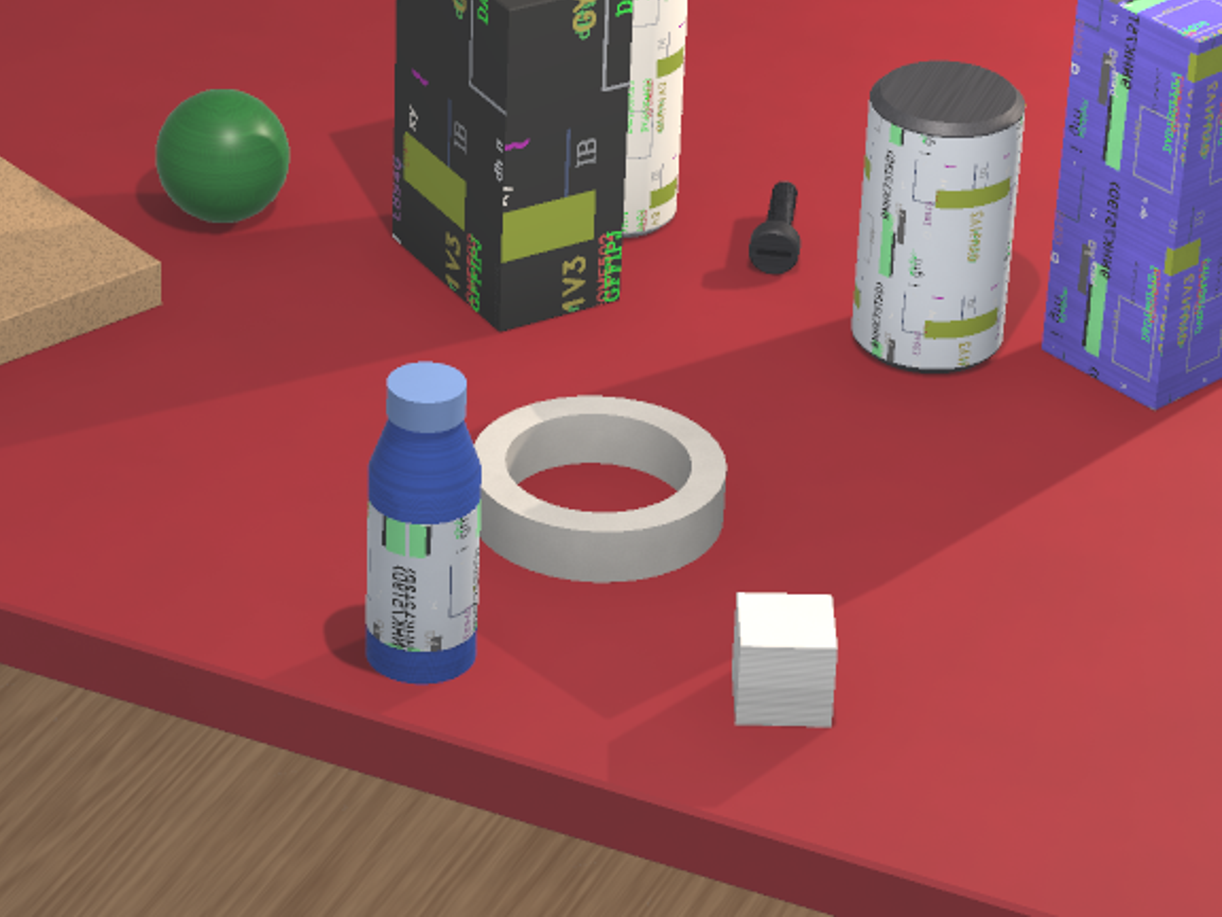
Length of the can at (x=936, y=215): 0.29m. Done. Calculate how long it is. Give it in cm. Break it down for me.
Actual size = 29.0 cm (your figure)
No estimate is needed, so the answer is 29.0 cm.
